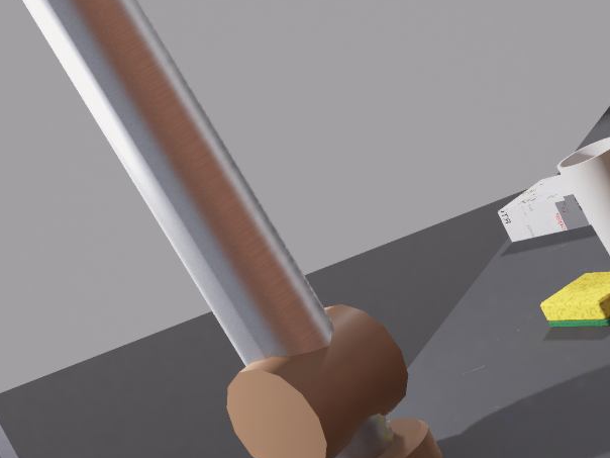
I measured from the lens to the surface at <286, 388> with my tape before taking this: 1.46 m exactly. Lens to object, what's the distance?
The depth is 1.46 m.
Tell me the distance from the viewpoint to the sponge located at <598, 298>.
1.66 m from the camera.
